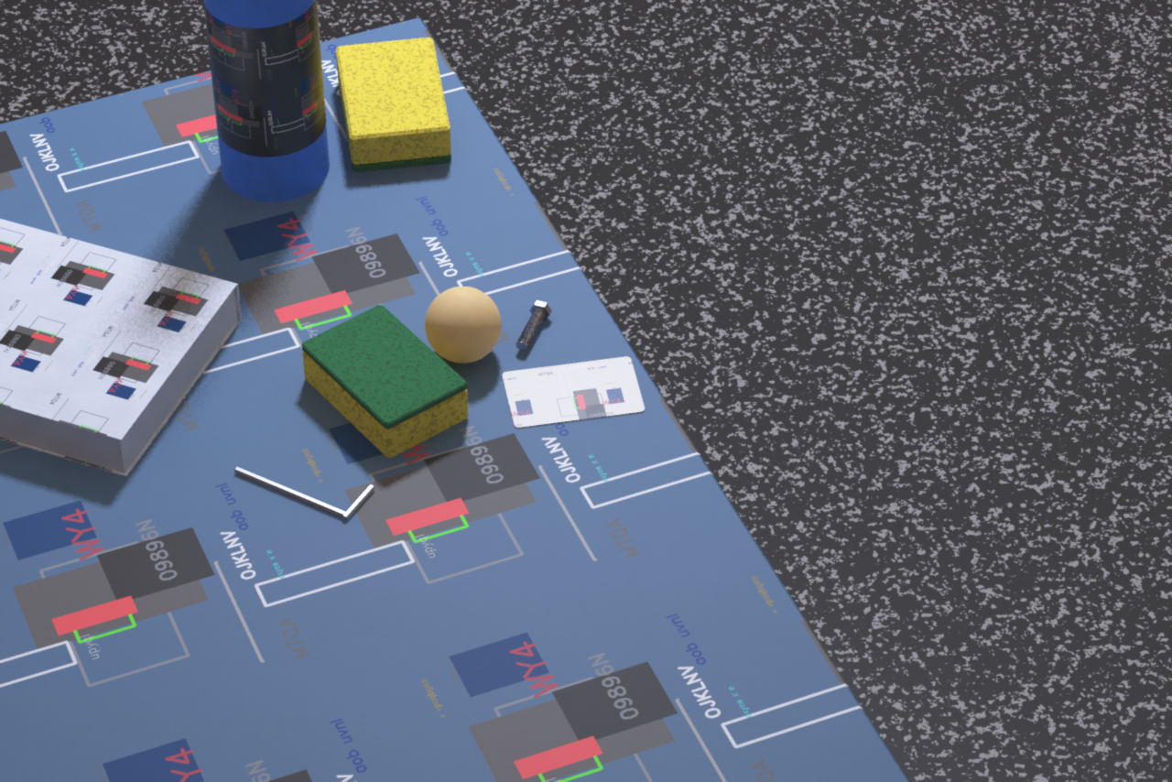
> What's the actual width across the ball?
0.05 m.
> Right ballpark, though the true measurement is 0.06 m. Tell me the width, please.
0.06 m.
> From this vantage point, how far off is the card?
2.74 m.
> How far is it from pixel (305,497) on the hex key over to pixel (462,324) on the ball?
0.2 m.
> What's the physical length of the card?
0.1 m.
